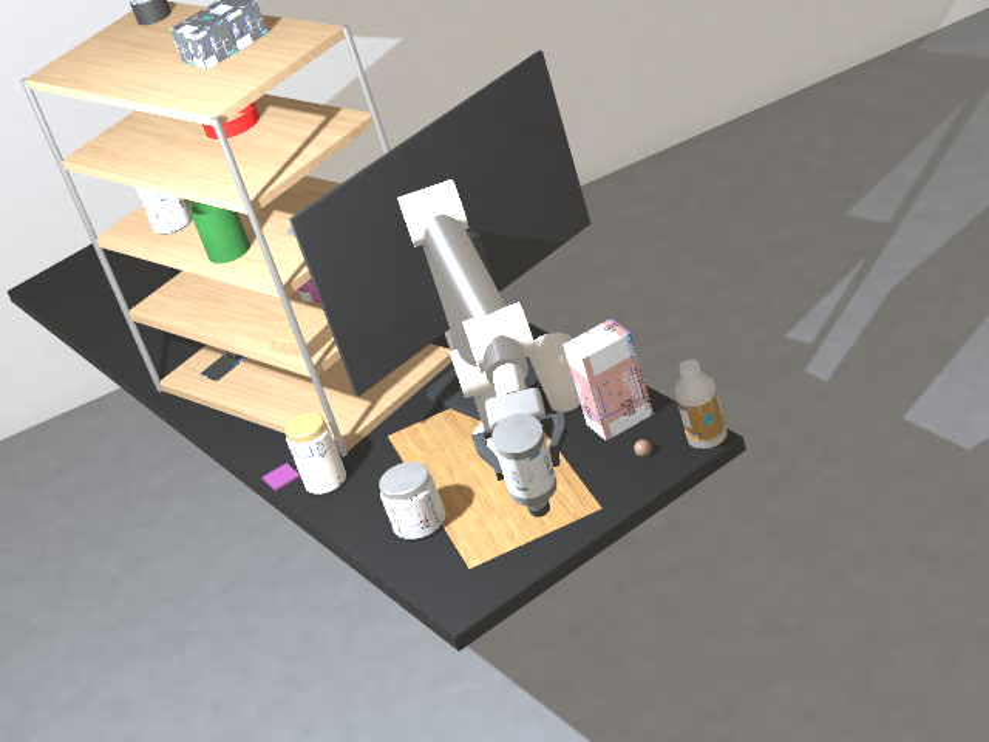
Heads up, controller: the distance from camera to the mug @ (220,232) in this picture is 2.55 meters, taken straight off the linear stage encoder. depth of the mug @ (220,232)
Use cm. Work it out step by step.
Distance ≈ 255.0 cm (your figure)
There's nothing to calculate: the depth is 255.0 cm.
